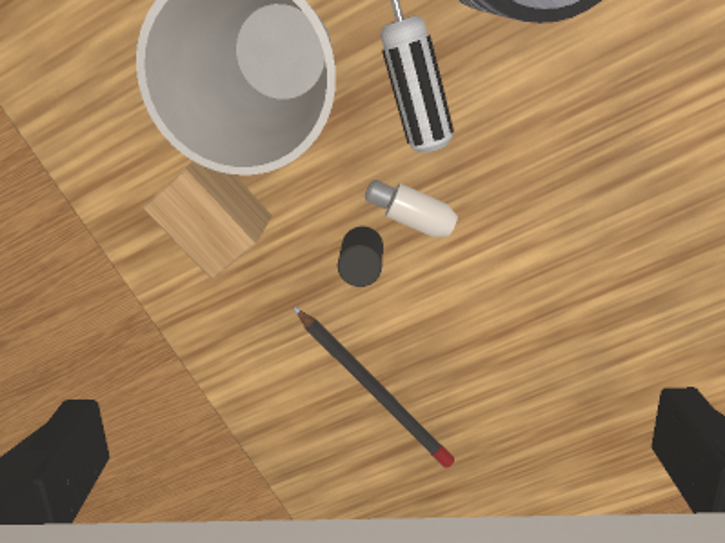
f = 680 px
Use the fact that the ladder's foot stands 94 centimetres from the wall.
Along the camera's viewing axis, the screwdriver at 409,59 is 31 centimetres out.
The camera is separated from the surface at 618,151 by 35 centimetres.
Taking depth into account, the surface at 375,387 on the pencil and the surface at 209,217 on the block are 15 centimetres apart.
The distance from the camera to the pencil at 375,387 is 40 centimetres.
